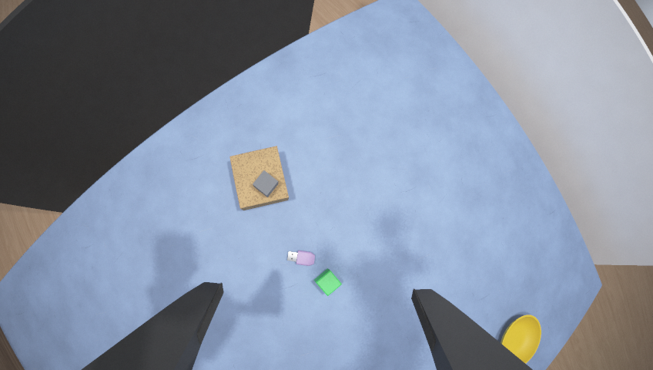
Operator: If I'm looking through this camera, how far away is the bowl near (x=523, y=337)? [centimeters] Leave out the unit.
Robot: 42.3
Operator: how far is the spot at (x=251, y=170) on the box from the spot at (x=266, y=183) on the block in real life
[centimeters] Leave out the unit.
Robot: 3.4
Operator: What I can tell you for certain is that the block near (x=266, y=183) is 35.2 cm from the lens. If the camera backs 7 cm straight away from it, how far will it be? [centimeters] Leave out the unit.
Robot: 42.2
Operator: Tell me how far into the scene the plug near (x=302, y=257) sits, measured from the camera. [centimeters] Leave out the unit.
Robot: 39.2
